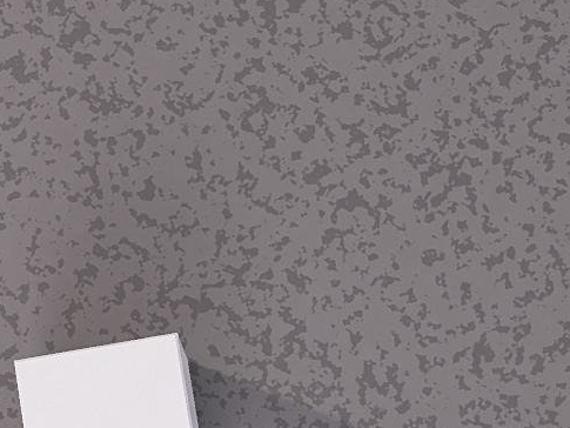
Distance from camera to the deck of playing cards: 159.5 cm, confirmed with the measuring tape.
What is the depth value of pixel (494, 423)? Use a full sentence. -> The distance between the lens and pixel (494, 423) is 34.1 cm.
